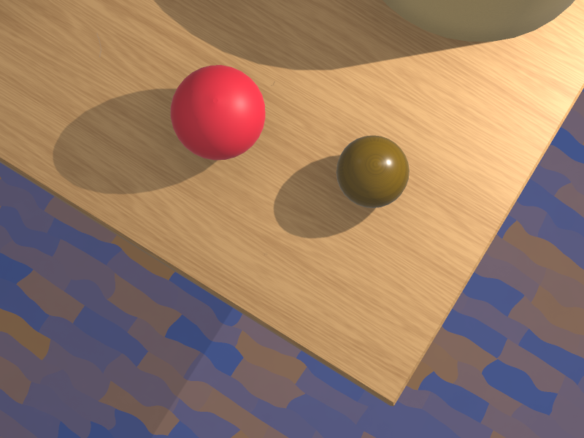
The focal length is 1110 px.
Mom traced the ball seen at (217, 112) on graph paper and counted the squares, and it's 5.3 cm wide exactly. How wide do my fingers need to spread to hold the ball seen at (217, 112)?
5.3 cm
